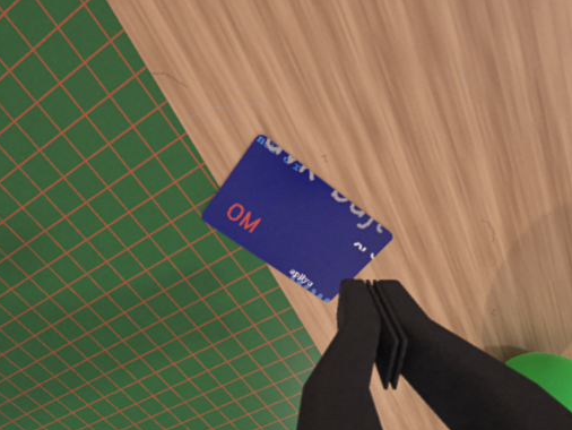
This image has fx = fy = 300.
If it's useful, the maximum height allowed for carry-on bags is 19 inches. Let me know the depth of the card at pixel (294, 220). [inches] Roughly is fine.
6 inches
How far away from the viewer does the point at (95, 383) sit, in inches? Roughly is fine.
8 inches
